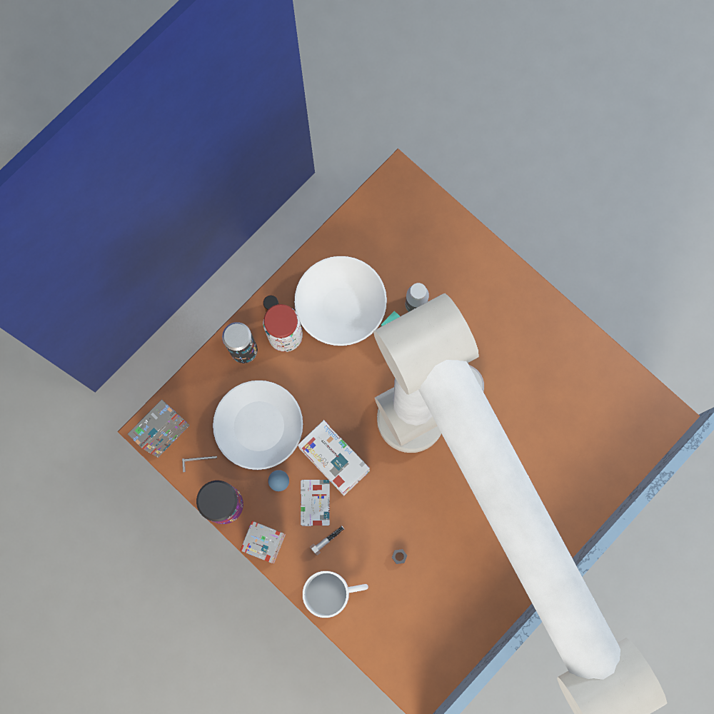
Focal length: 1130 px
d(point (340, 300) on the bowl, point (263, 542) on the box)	0.5 m
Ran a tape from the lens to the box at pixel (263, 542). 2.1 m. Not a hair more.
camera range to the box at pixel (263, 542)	2.1 m
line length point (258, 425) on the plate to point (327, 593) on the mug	0.4 m
